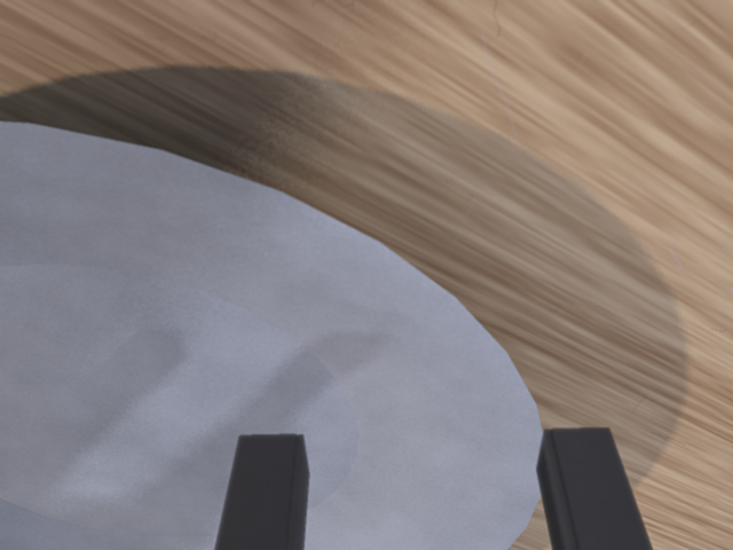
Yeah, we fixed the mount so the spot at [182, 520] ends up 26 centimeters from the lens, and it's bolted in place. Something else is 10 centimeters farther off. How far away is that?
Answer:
Going by the figure you gave, it's 36 centimeters.
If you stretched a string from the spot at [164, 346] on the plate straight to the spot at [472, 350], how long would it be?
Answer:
Straight line: 8.3 centimeters.
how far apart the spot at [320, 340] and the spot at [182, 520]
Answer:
Straight line: 11.9 centimeters.
